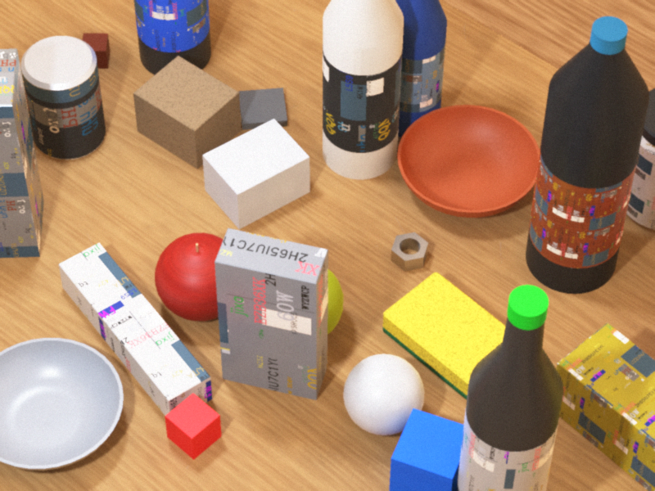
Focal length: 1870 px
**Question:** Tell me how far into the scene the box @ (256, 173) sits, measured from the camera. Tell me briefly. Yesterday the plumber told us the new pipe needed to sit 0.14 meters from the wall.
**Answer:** The depth of the box @ (256, 173) is 1.81 meters.

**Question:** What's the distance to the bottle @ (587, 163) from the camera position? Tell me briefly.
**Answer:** The bottle @ (587, 163) sits 1.65 meters from the camera.

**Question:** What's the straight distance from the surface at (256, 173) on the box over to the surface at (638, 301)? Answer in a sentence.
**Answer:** A straight line from the surface at (256, 173) on the box to the surface at (638, 301) would be 0.39 meters long.

